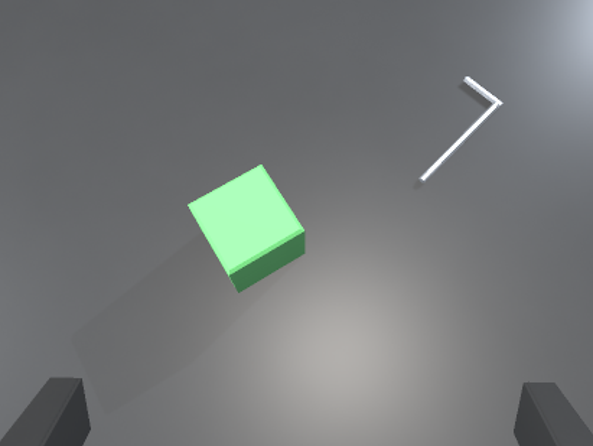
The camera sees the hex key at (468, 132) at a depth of 23.7 centimeters.
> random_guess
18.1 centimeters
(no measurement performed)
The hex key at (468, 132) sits 23.7 centimeters from the camera.
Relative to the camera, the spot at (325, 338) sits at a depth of 21.2 centimeters.
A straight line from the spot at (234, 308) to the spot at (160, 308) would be 2.8 centimeters long.
